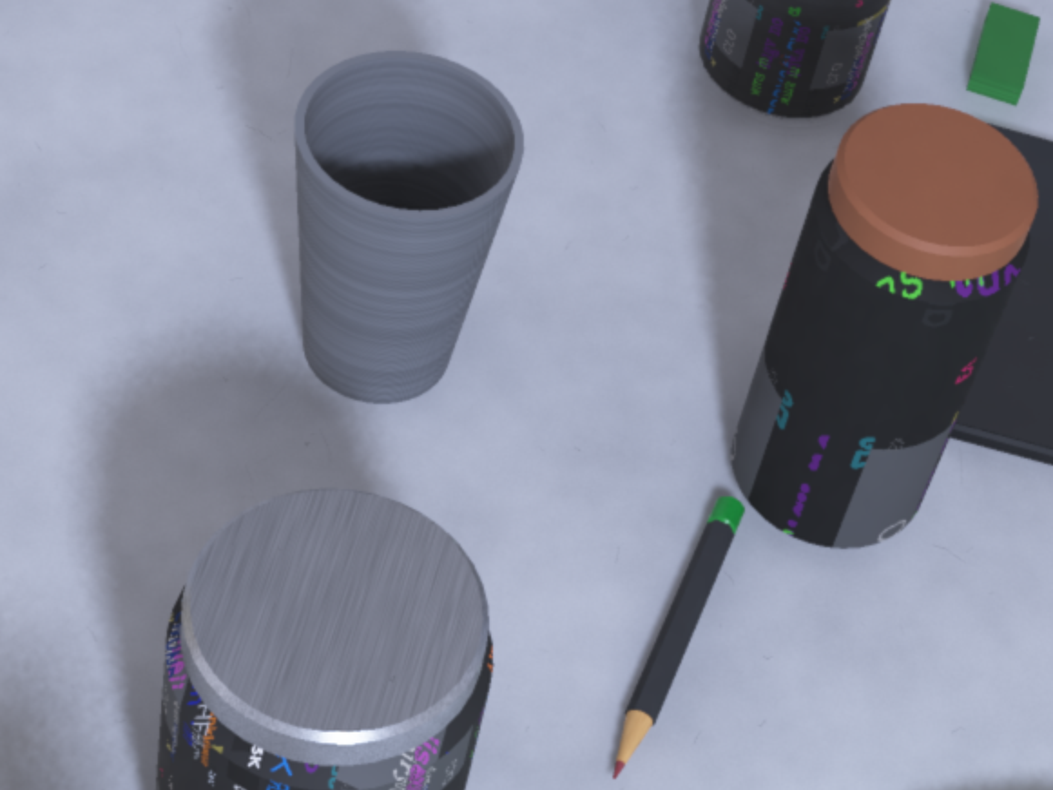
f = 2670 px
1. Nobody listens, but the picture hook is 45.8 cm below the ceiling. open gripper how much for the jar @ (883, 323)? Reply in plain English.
It's about 6.5 cm across.
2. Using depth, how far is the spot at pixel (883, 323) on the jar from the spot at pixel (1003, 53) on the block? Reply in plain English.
Around 28.2 cm, point to point.
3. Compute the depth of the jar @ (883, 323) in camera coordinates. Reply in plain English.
About 80.4 cm from the camera.
